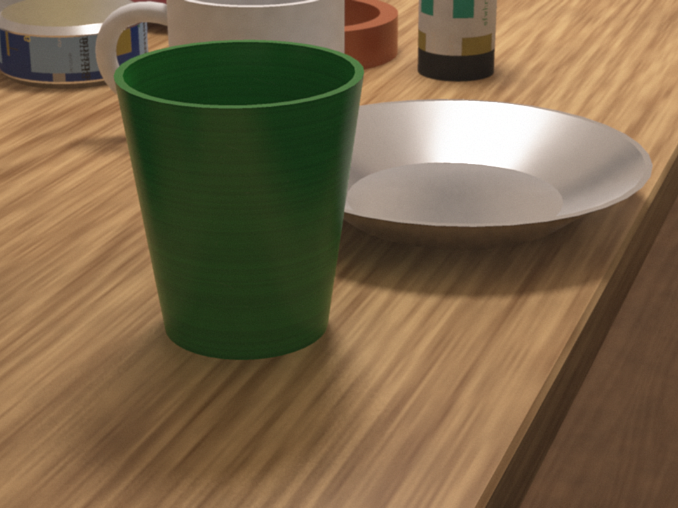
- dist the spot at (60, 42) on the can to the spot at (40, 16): 0.031 m
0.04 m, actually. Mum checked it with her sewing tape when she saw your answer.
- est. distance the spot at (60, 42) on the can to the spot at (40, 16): 0.04 m
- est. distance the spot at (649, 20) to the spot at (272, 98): 0.619 m
